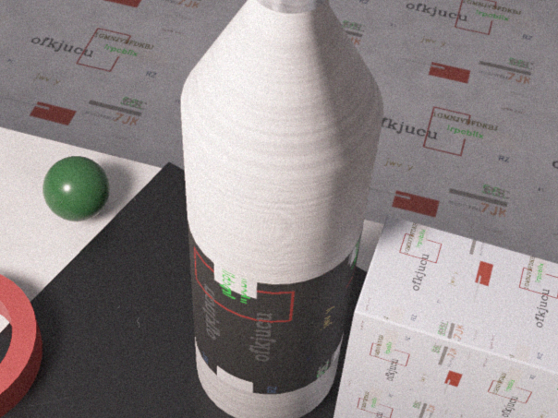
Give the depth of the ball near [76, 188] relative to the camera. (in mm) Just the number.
626
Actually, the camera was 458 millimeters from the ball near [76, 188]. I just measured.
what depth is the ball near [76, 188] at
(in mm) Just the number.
458
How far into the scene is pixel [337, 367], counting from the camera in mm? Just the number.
436
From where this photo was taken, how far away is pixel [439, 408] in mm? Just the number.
349
